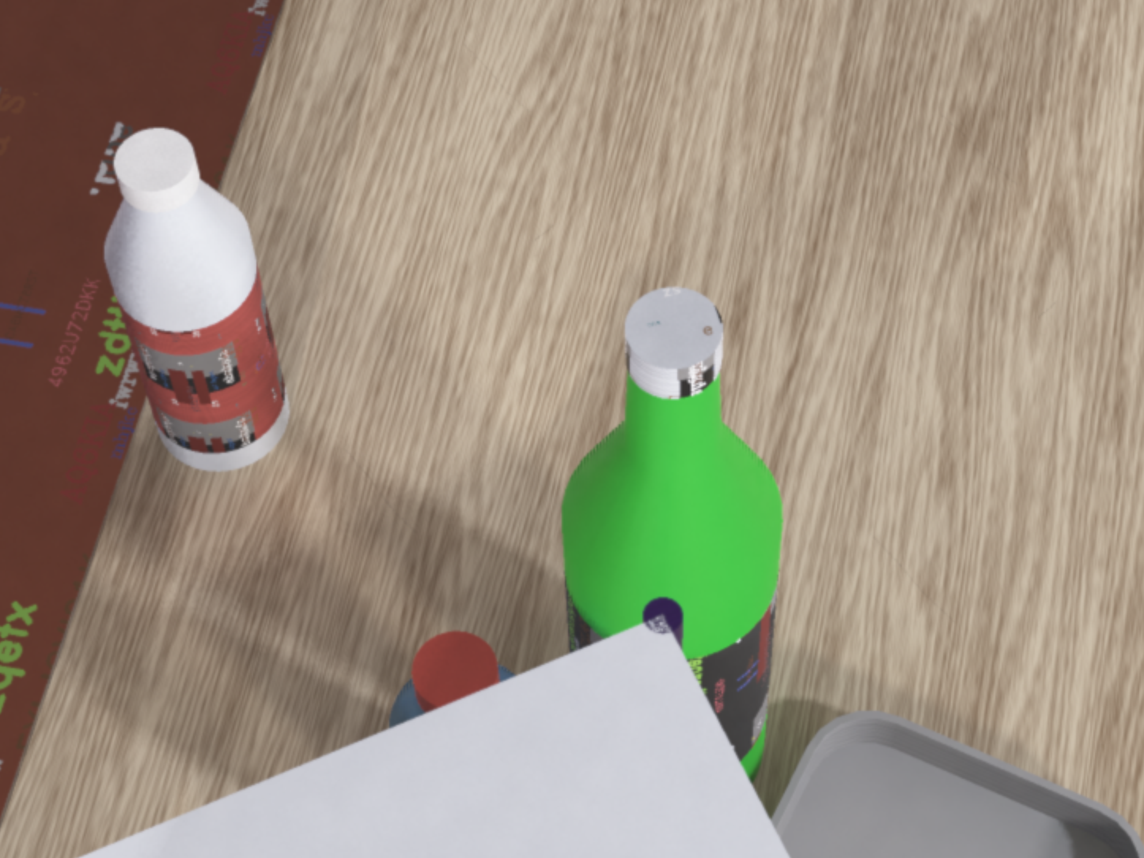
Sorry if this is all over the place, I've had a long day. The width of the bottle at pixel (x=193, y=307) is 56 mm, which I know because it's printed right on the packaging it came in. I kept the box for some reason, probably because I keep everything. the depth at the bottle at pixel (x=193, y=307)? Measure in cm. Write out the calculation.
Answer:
Physical size = 5.6 cm (as stated)
Opposite edges: (122, 316), (260, 281)
Size in the image = √((260 − 122)² + (316 − 281)²) = 142 px
Focal length ≈ 2580 px
Distance from the camera = focal length × physical size / size in the image = 2580 × 5.6 / 142 = 101.7 cm
